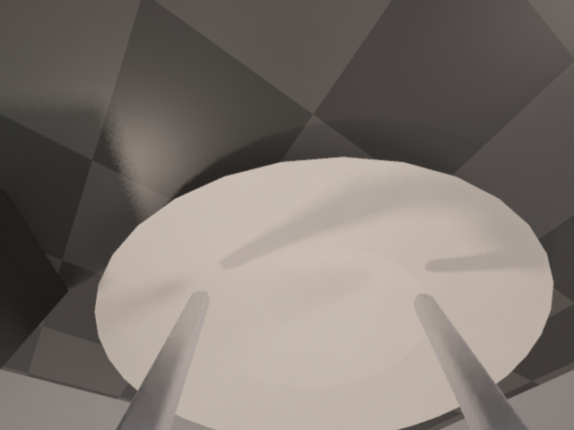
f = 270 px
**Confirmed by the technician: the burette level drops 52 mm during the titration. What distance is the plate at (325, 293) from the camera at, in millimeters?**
134

